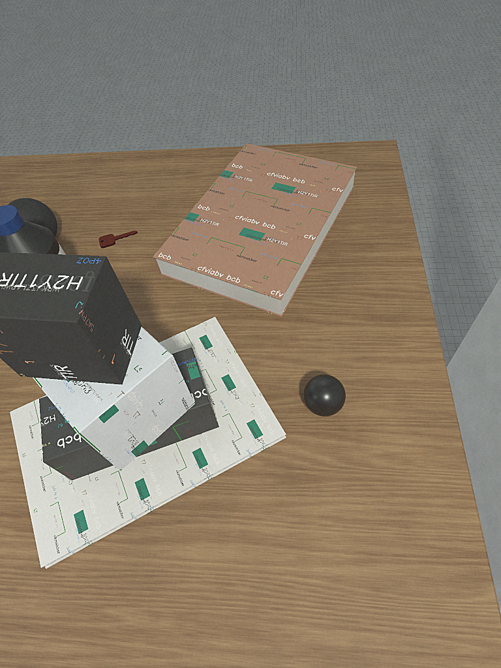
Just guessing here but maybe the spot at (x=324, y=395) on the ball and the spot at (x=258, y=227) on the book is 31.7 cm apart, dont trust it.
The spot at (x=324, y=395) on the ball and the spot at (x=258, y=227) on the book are 24.1 cm apart.
